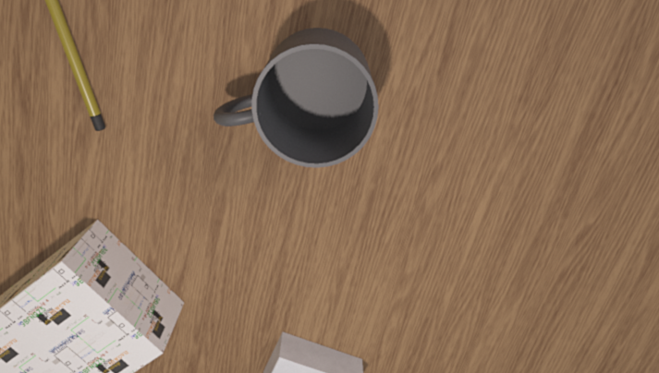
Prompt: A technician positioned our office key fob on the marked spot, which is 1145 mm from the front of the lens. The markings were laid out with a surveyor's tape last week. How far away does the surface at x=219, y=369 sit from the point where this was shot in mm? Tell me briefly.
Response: The depth is 580 mm.

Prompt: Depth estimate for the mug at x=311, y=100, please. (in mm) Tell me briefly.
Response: Maybe 459 mm.

